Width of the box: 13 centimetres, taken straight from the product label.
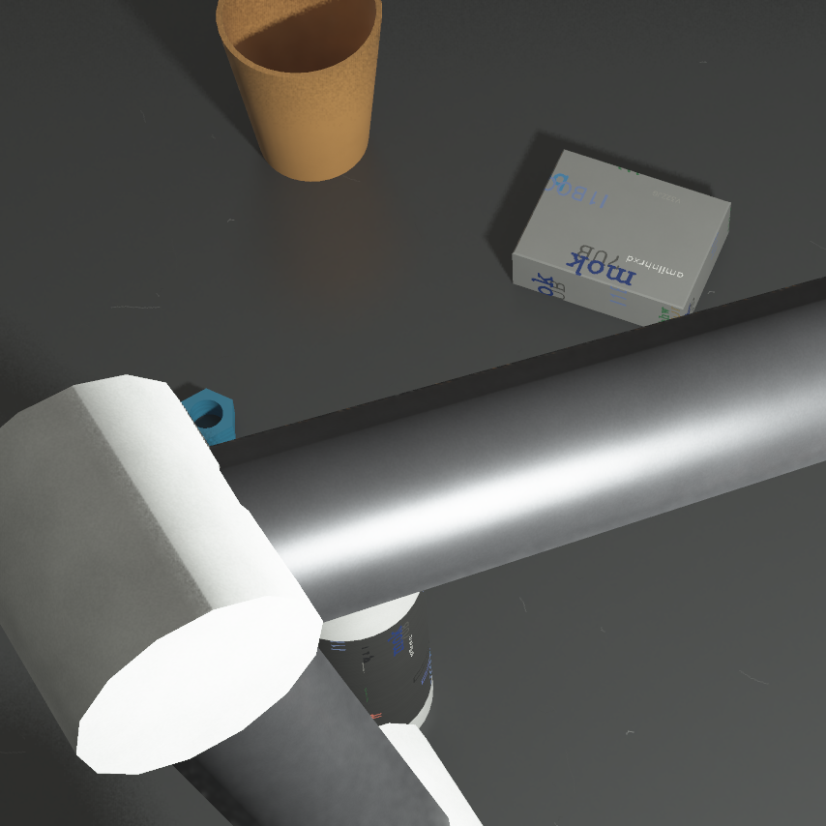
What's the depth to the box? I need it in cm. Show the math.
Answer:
Actual size ≈ 13.0 cm (your figure)
Endpoints: (532, 214), (710, 271)
Apparent size = √((710 - 532)² + (271 - 214)²) = 187 px
Focal length ≈ 2950 px
Depth = focal length · actual size / apparent size = 2950 · 13.0 / 187 = 205.1 cm
